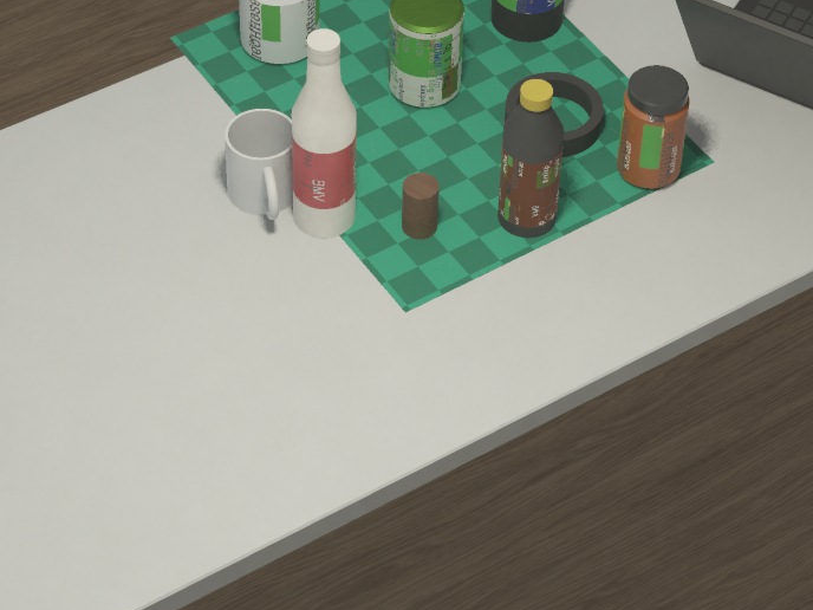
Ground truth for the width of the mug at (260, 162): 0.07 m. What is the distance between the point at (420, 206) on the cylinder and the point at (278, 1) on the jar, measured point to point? 0.32 m
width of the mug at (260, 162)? 0.07 m
